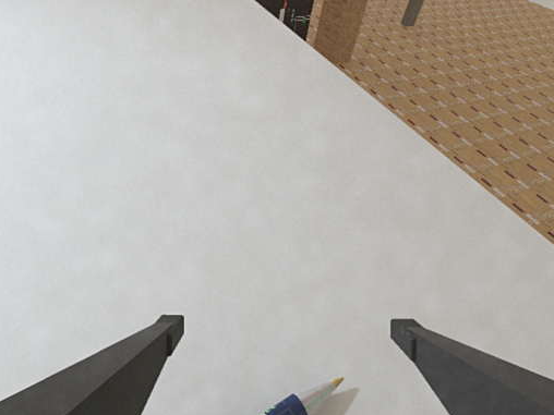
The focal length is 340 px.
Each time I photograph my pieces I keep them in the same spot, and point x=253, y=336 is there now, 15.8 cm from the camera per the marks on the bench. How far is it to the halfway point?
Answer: 7.9 cm
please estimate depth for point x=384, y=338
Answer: roughly 16.7 cm
